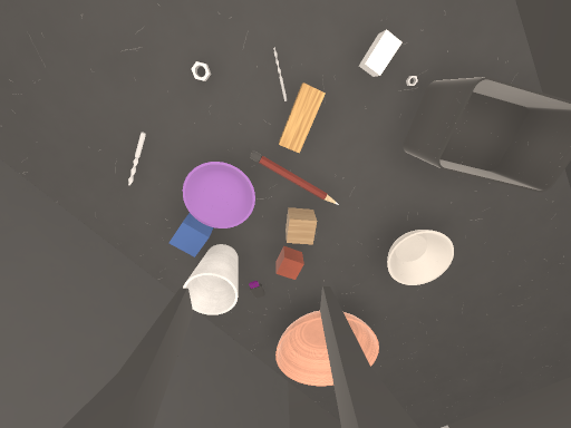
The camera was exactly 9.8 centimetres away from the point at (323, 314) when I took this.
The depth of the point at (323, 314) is 9.8 centimetres.
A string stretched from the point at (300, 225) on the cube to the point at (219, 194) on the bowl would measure 9.2 centimetres.
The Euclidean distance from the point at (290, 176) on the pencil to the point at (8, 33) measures 26.2 centimetres.
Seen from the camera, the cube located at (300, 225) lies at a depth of 26.4 centimetres.
